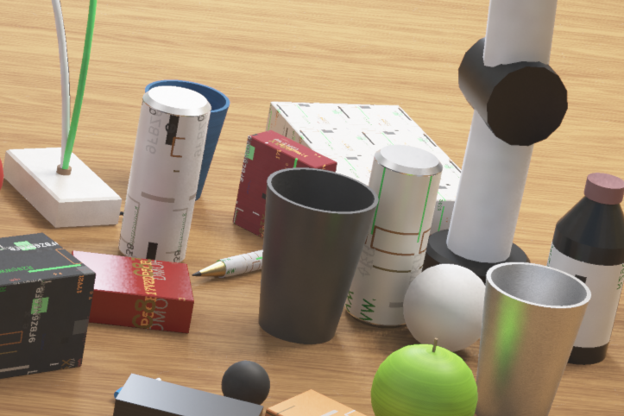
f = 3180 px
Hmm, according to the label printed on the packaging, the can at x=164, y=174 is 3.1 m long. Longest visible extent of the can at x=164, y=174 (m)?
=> Roughly 0.13 m. The 3.1 m figure must have the wrong number or unit.
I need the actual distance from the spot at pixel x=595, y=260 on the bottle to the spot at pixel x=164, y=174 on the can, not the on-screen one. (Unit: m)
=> Straight line: 0.33 m.
